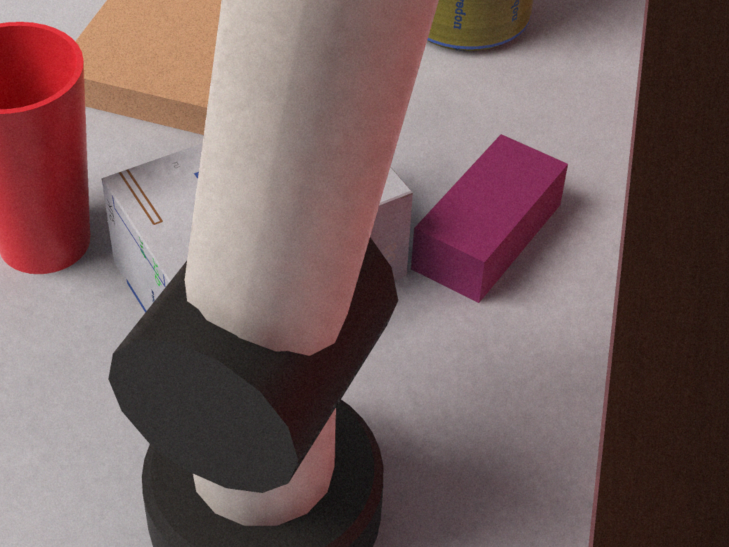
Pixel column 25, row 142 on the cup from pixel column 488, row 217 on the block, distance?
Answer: 8.8 inches
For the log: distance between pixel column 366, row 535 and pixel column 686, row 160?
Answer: 53.3 inches
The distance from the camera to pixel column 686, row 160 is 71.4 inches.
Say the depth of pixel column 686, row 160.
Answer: 71.4 inches
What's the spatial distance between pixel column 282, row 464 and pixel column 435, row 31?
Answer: 15.5 inches
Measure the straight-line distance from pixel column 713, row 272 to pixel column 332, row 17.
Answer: 55.1 inches
